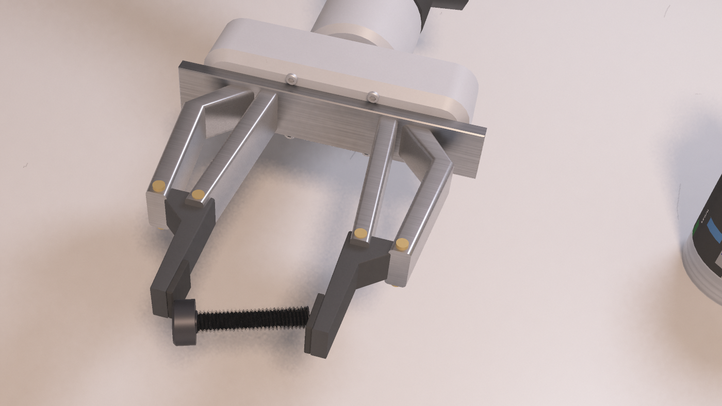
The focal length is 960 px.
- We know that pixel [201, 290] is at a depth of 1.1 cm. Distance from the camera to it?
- Roughly 43.2 cm. The 1.1 cm figure must have the wrong number or unit.
